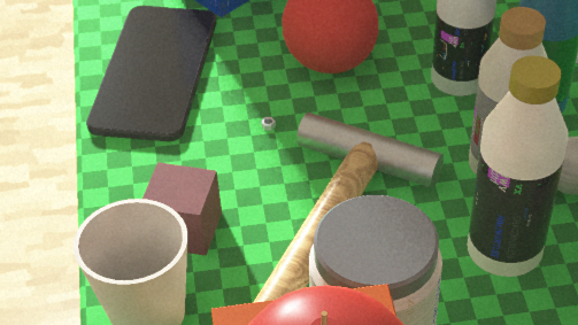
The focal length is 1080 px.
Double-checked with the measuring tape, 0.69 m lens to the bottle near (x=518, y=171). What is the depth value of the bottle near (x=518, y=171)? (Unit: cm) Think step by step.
Depth = 69.0 cm (as stated)
Answer: 69.0 cm
